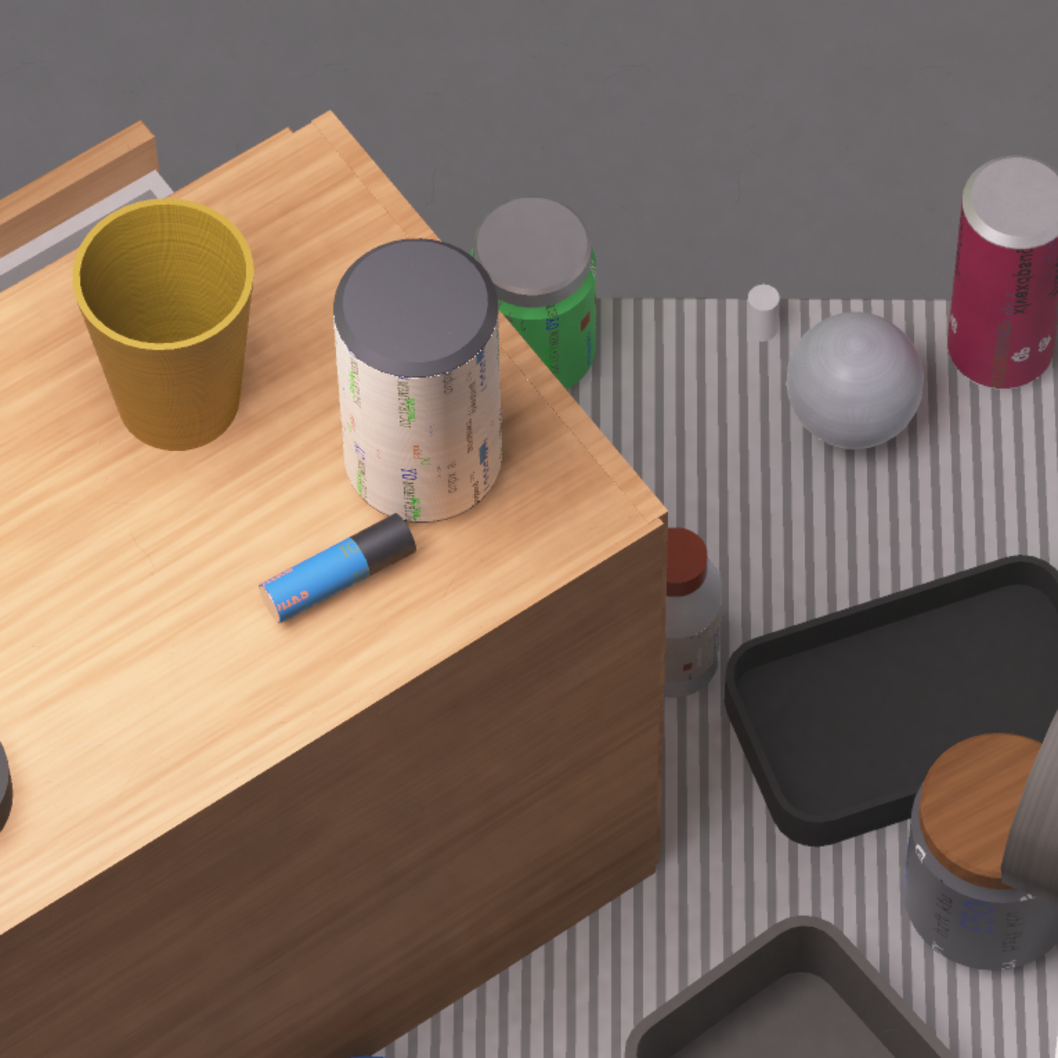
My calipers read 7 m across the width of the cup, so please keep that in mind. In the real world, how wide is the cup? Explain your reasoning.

7 m can't be right, so I'll go by the picture.
Depth ~ 219.7 cm
Endpoints: (95, 351), (251, 293)
Apparent size = sqrt((251 - 95)**2 + (351 - 293)**2) = 166 px
Focal length ~ 5420 px
Physical size = depth * apparent size / focal length = 219.7 * 166 / 5420 = 6.7 cm
